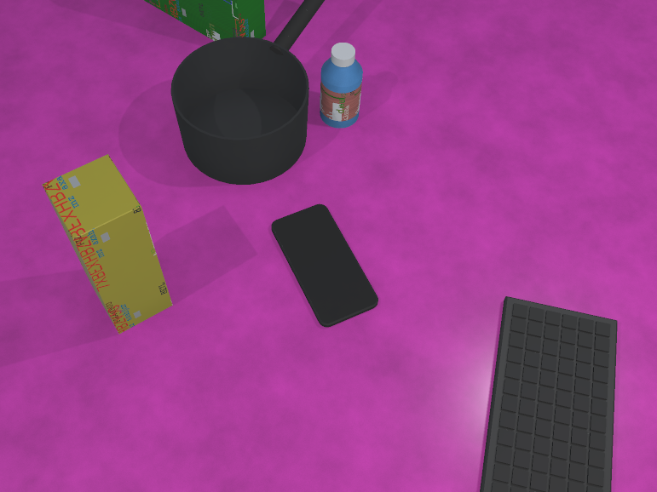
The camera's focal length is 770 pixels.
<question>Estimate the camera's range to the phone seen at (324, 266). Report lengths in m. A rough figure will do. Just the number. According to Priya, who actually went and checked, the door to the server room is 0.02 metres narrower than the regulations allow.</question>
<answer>0.92</answer>
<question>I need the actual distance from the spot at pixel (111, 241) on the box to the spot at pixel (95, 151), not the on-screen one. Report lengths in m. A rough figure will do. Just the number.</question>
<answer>0.32</answer>
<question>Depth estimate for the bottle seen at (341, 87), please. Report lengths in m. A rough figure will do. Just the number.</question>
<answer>0.97</answer>
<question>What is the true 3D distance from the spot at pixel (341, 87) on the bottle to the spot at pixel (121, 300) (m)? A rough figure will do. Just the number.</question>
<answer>0.38</answer>
